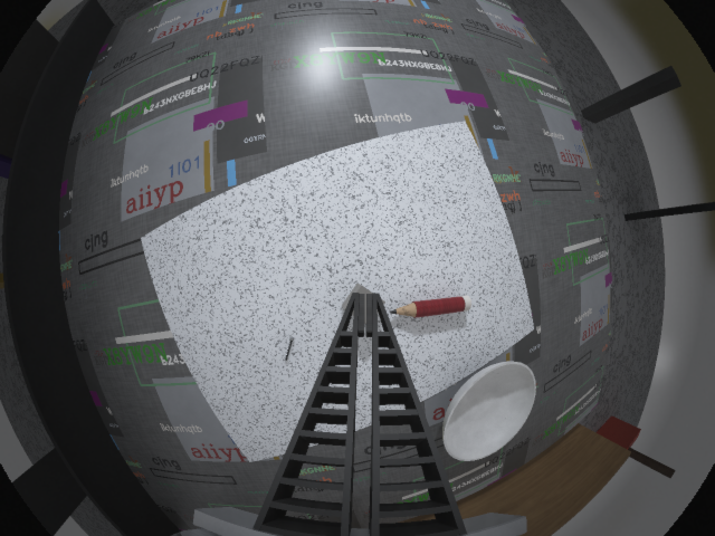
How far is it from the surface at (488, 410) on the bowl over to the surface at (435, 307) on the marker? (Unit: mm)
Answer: approximately 201 mm
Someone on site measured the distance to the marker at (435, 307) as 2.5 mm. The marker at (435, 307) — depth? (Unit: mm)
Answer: It looks closer to 262 mm, so I'd double-check that 2.5 mm.
